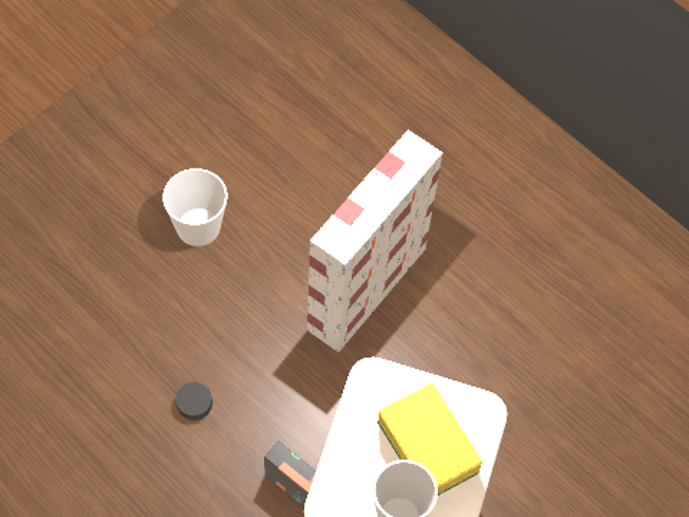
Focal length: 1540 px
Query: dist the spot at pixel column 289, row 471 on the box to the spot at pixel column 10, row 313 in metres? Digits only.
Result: 0.46
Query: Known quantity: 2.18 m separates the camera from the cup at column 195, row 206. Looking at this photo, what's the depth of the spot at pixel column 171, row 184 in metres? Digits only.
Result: 2.11
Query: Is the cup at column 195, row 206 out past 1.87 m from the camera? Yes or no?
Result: yes
